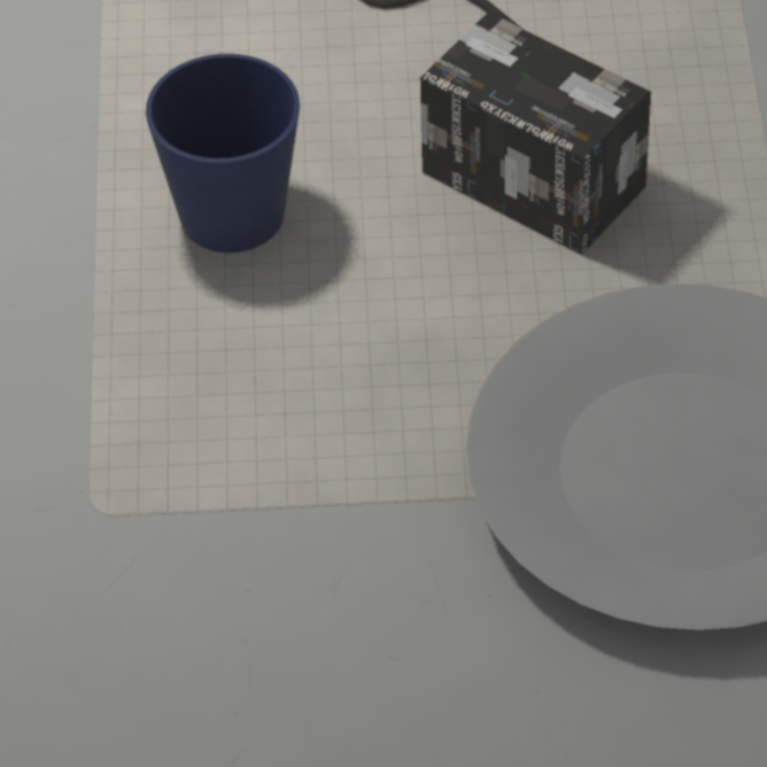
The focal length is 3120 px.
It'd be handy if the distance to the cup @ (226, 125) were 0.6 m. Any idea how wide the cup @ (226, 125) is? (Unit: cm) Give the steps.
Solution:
Depth ~ 175.1 cm
Edge pixels: (157, 152), (293, 152)
Size in the image = 293 - 157 = 136 px
Actual size = depth * size in the image / focal length = 175.1 * 136 / 3120 = 7.6 cm
